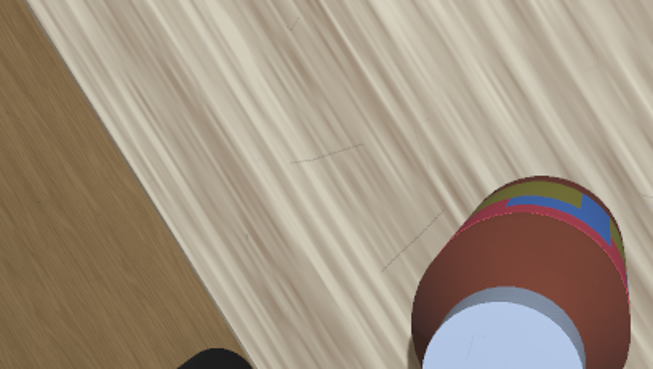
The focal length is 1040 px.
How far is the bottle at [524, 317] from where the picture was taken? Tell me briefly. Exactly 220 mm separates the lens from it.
220 mm, as you mentioned.
